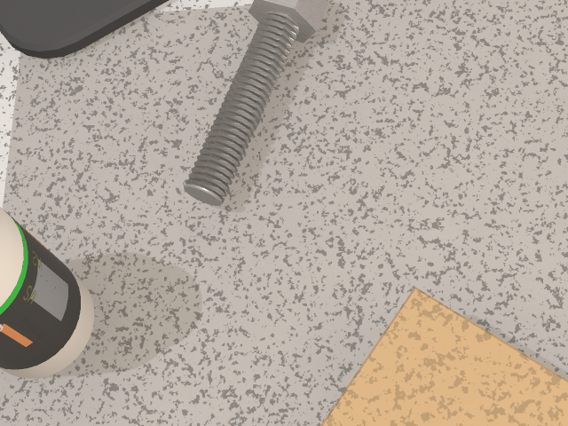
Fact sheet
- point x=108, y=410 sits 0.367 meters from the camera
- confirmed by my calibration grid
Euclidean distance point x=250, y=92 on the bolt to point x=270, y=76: 0.011 meters
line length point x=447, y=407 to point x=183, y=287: 0.115 meters
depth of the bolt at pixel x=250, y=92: 0.383 meters
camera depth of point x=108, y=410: 0.367 meters
